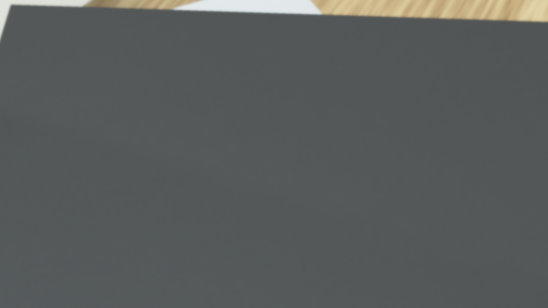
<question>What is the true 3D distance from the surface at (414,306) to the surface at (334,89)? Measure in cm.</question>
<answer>7.4cm</answer>
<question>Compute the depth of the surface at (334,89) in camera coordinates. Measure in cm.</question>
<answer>28.4cm</answer>
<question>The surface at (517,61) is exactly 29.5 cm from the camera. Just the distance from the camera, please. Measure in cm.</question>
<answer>29.5cm</answer>
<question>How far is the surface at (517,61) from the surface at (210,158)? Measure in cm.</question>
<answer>9.4cm</answer>
